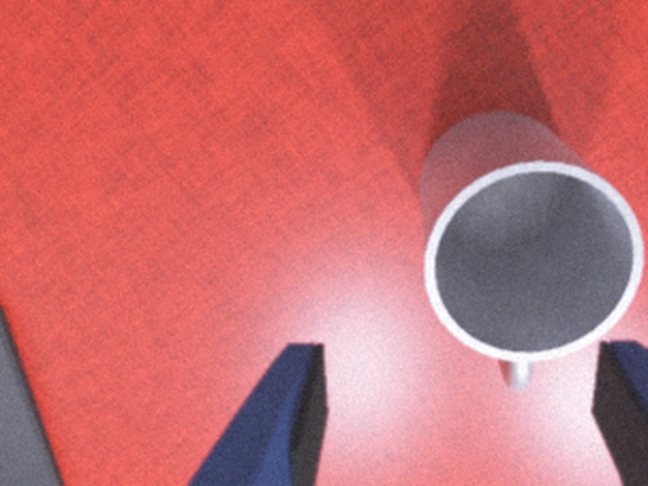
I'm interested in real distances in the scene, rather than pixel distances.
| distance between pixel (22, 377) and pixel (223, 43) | 0.223 meters |
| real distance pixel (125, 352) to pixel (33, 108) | 0.138 meters |
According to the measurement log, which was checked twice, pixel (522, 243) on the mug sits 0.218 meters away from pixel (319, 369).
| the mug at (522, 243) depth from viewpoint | 0.305 meters |
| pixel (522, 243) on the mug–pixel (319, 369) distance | 0.218 meters |
